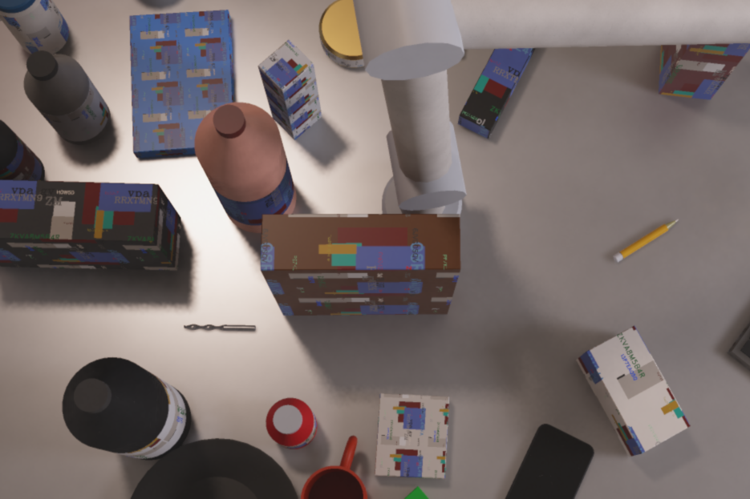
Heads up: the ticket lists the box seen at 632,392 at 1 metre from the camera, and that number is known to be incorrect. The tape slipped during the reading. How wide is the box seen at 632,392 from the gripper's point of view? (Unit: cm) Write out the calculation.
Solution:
Depth ~ 143.6 cm
Endpoints: (602, 408), (662, 376)
Size in the image = sqrt((662 - 602)**2 + (408 - 376)**2) = 68 px
Focal length ~ 1260 px
Actual size = depth * size in the image / focal length = 143.6 * 68 / 1260 = 7.7 cm
